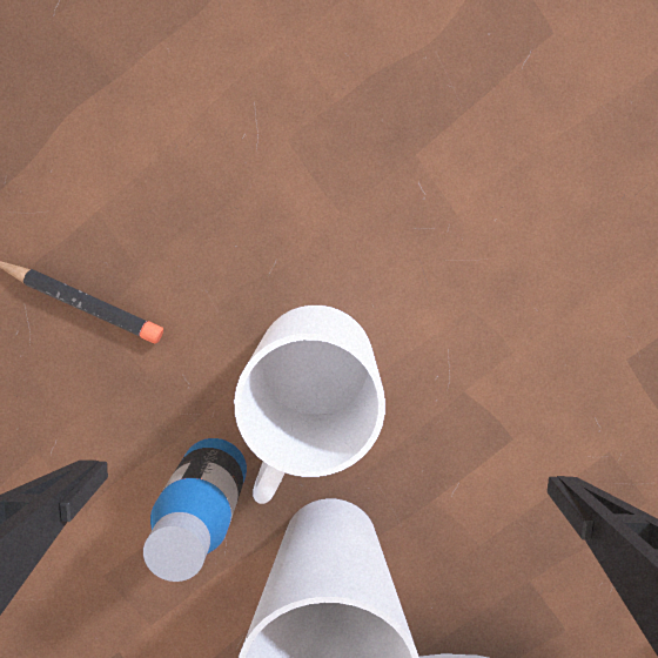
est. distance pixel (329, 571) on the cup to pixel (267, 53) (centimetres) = 28
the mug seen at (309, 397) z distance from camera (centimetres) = 35
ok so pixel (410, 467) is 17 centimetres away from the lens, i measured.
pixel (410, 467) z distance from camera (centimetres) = 17
